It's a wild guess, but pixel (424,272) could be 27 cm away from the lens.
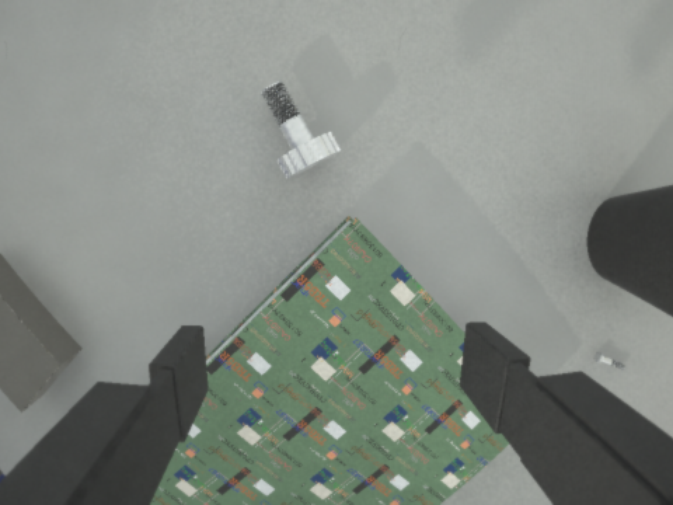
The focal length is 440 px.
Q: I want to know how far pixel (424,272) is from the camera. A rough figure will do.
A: ~22 cm
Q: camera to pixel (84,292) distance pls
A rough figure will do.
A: ~21 cm
